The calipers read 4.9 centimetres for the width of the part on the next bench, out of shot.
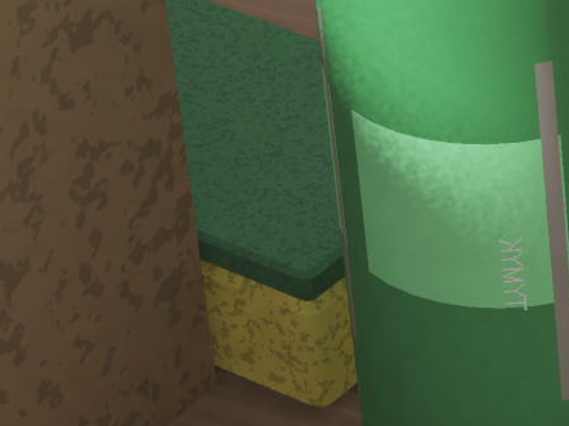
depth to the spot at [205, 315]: 78.8 centimetres
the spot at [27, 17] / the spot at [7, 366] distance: 5.7 centimetres
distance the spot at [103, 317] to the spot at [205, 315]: 2.7 centimetres
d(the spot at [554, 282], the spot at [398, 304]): 2.5 centimetres
